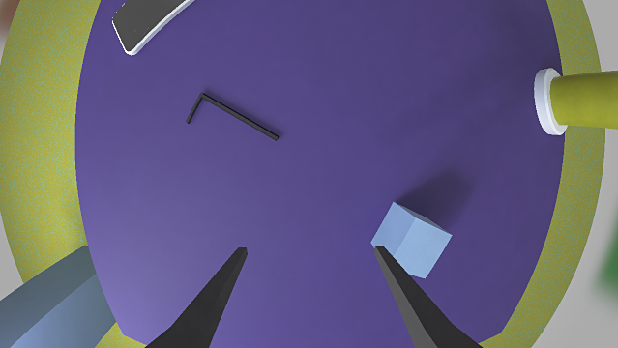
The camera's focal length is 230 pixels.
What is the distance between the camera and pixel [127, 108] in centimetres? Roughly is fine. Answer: Around 16 cm.
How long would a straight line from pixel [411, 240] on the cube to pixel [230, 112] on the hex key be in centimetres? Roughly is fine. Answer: 16 cm or so.
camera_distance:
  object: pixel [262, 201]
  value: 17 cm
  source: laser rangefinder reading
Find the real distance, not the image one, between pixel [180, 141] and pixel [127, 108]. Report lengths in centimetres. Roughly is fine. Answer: It comes to 7 cm.
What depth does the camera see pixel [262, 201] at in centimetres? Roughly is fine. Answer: That's 17 cm.
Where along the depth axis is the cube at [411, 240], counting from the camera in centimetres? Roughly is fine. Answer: The depth is 14 cm.
